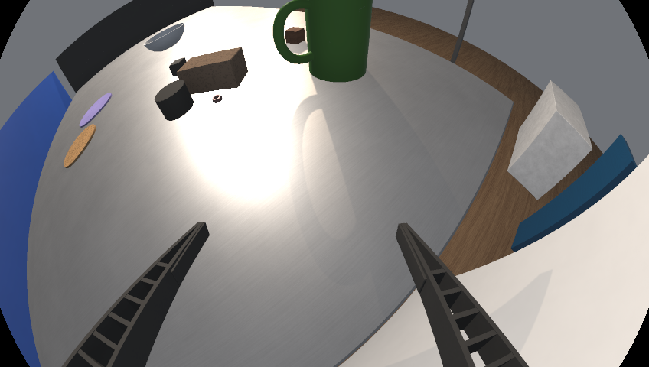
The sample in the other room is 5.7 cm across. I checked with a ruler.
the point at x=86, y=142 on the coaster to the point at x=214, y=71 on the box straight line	26.8 cm
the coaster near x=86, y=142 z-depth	18.7 cm
